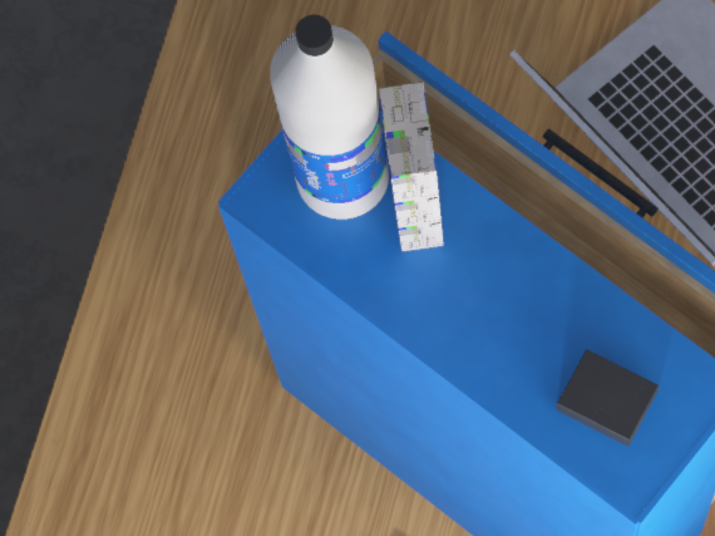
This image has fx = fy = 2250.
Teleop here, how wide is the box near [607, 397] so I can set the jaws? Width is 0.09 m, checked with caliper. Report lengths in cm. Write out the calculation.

Actual span ≈ 9.0 cm (as stated)
No estimate is needed, so the answer is 9.0 cm.
